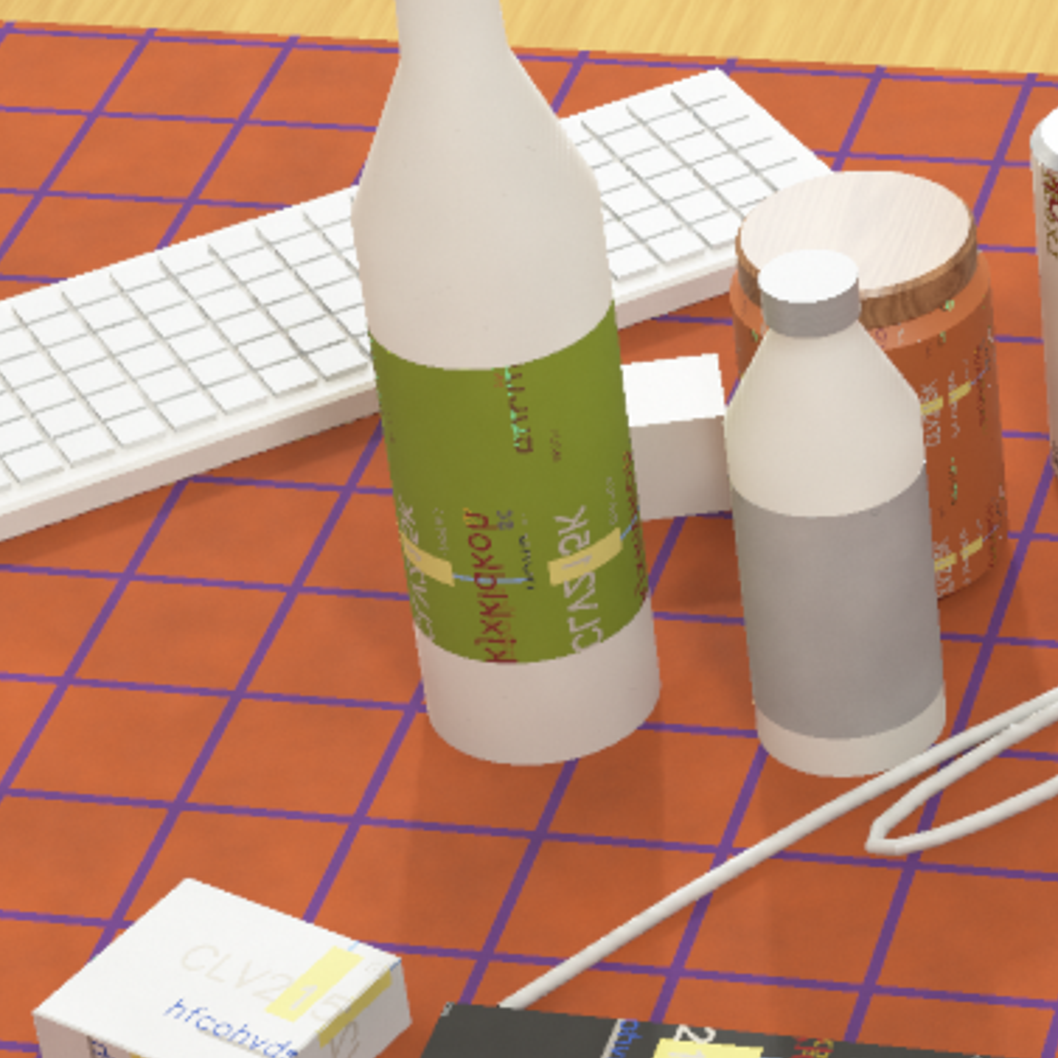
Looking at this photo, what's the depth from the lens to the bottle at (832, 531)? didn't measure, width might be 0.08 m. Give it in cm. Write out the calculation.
Real span ≈ 5.9 cm
Opposite edges: (735, 521), (928, 504)
Span in the image = sqrt((928 - 735)^2 + (521 - 504)^2) = 194 px
Focal length ≈ 5150 px
Distance from the camera = focal length * real span / span in the image = 5150 * 5.9 / 194 = 156.6 cm
